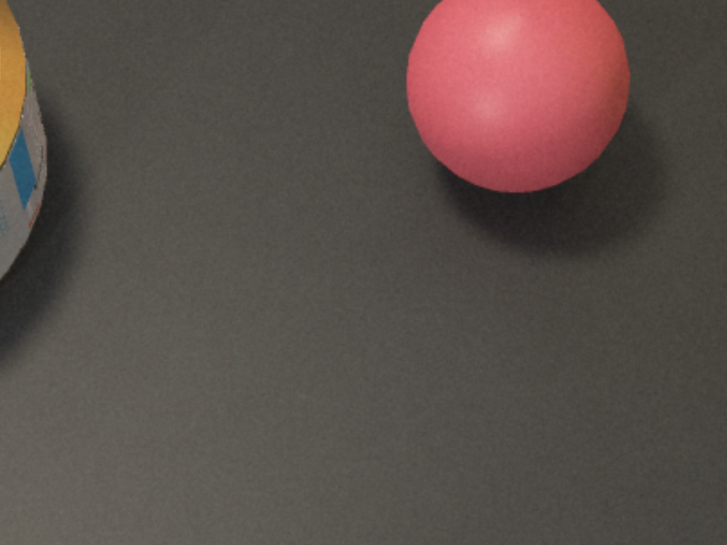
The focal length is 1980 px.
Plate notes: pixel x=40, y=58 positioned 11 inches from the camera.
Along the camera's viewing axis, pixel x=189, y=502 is 9.6 inches out.
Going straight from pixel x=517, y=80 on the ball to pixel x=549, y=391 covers 1.6 inches.
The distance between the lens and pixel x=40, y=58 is 11 inches.
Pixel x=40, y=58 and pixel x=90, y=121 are 0.5 inches apart.
